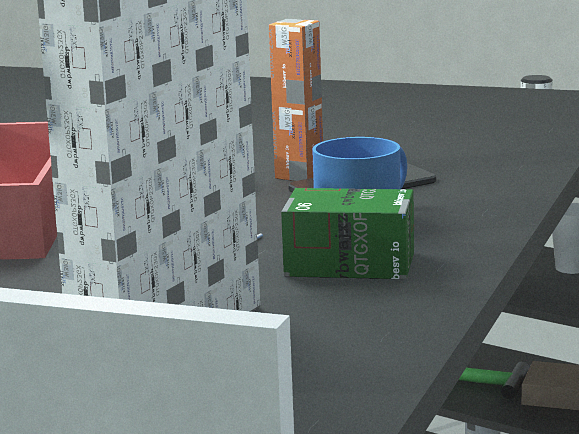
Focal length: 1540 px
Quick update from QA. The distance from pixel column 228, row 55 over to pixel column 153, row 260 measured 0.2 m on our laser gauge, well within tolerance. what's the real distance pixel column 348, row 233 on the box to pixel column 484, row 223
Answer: About 0.23 m.
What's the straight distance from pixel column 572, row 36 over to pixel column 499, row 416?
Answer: About 1.98 m.
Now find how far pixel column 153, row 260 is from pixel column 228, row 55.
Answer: 0.2 m.
